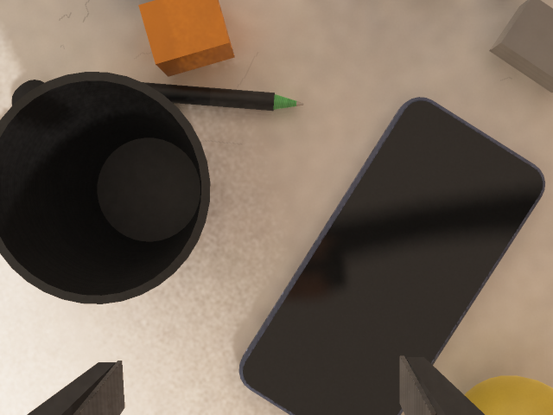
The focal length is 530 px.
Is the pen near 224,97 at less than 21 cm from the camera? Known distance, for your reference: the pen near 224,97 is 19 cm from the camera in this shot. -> yes
